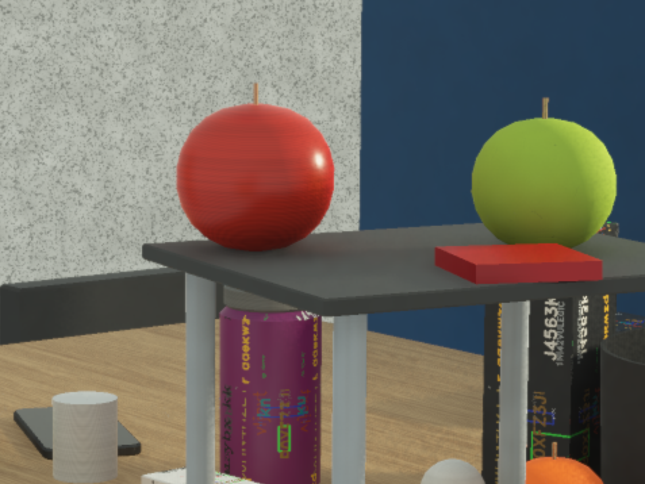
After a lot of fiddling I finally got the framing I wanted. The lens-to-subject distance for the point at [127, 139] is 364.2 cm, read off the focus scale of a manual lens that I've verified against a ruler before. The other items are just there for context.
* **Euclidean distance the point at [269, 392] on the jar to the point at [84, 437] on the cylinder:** 10.3 cm
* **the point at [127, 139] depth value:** 364.2 cm
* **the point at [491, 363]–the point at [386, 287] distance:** 39 cm
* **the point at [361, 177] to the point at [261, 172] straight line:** 93.6 cm
